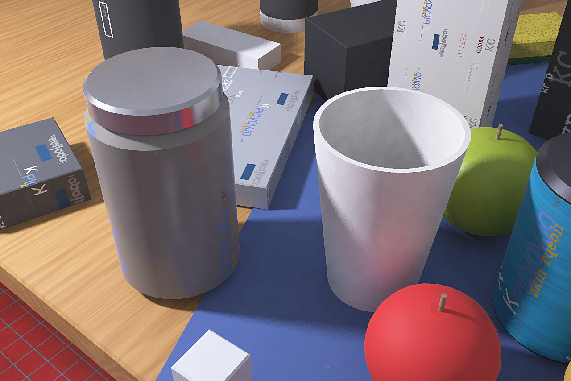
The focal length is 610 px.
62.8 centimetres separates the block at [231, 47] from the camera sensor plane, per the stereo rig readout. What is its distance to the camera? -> 62.8 centimetres
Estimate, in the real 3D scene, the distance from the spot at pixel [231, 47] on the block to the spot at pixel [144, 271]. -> 32.6 centimetres
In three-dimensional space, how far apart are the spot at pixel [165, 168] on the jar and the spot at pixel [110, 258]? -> 13.2 centimetres
